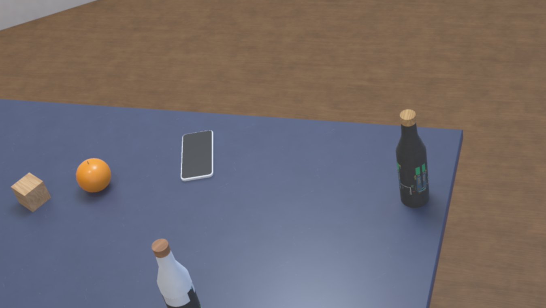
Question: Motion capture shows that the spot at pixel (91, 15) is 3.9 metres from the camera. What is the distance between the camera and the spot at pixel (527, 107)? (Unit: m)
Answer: 3 metres from the camera.

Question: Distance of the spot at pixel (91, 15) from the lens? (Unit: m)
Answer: 3.9 metres.

